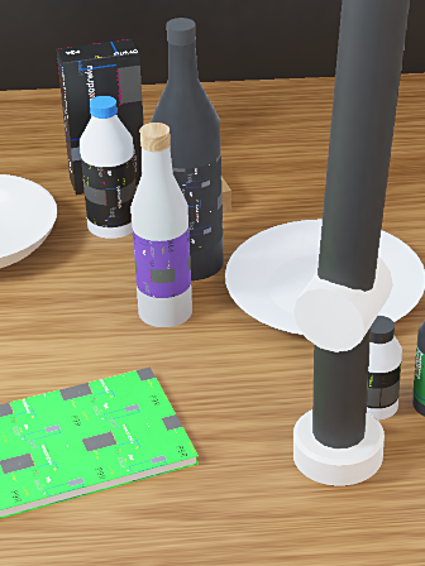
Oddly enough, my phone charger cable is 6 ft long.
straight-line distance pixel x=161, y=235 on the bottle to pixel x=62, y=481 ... 1 ft
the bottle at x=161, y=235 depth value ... 5 ft
